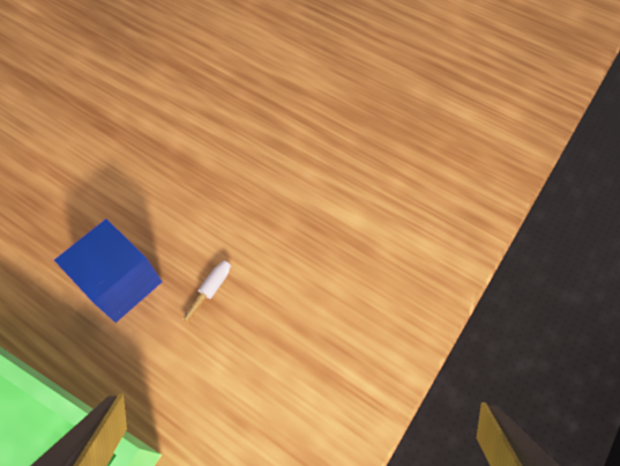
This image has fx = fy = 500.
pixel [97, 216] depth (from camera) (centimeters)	30.6
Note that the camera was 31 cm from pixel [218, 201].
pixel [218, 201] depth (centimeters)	31
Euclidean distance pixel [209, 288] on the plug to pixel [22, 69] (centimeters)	22.8
